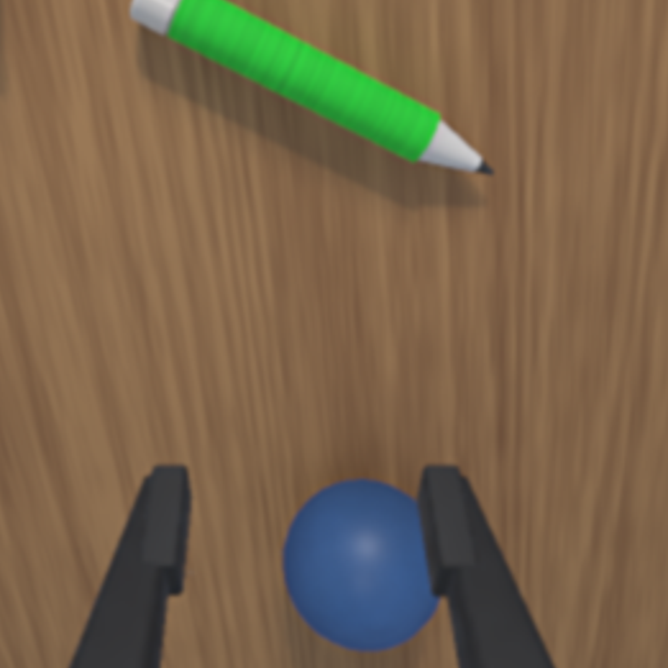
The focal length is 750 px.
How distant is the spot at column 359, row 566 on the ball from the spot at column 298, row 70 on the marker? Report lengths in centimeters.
15.3
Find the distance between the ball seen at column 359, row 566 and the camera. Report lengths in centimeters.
24.2
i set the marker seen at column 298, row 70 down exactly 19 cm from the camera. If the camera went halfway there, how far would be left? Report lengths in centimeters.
9.5
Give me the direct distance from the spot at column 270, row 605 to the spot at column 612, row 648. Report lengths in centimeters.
13.7
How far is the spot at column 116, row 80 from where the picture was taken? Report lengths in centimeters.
19.9
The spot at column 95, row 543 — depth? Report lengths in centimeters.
26.7
